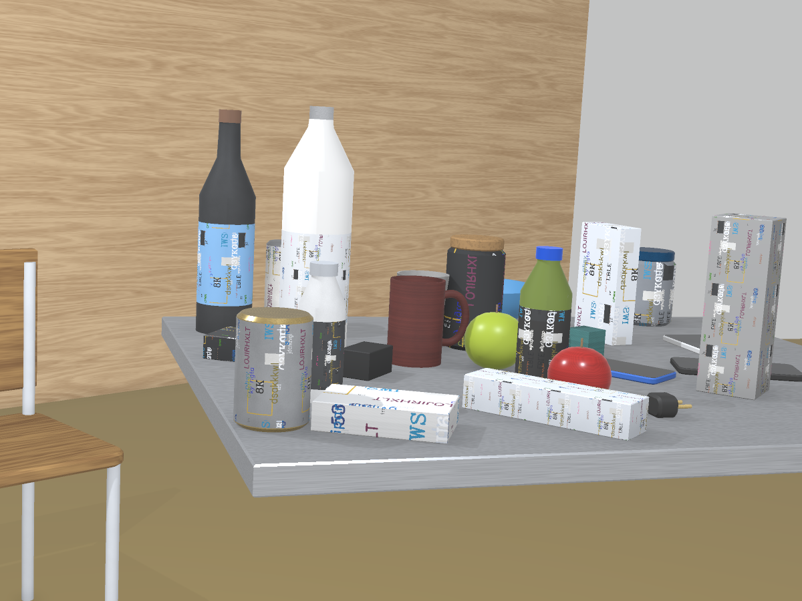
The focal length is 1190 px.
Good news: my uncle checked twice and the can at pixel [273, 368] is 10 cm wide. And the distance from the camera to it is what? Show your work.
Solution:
Physical size = 10.0 cm (as stated)
Opposite edges: (234, 368), (310, 371)
Size in pixels = sqrt((310 - 234)**2 + (371 - 368)**2) = 76 px
Depth = focal length * physical size / size in pixels = 1190 * 10.0 / 76 = 156.6 cm
